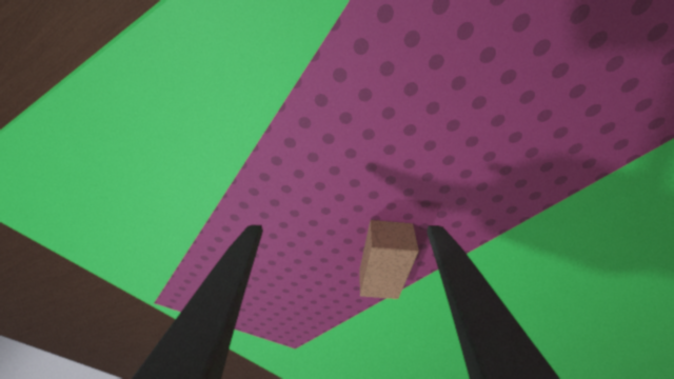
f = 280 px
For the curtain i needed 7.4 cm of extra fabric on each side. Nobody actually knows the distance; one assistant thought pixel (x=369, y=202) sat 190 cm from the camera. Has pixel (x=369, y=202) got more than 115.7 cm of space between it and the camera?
no
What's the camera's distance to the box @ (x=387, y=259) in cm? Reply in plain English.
About 23.6 cm.
